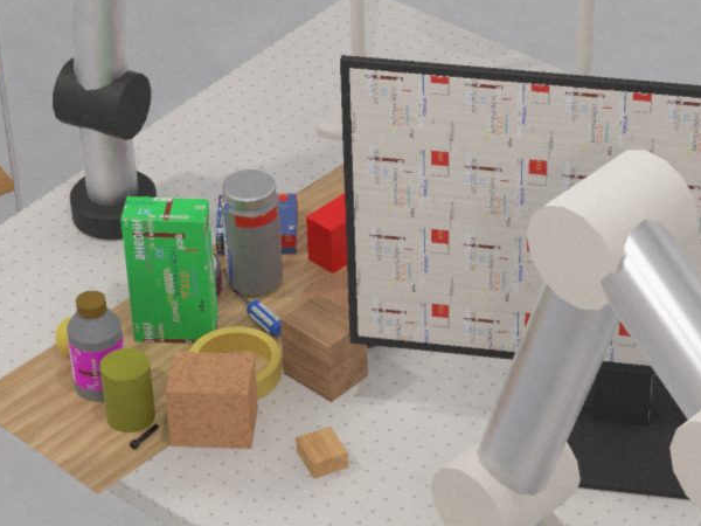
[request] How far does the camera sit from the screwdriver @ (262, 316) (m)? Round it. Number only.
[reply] 2.5
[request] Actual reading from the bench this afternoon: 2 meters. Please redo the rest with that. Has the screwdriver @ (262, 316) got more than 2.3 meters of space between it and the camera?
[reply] No
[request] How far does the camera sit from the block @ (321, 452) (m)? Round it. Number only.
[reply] 1.9
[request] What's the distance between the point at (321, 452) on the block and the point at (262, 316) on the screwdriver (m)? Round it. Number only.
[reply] 0.2
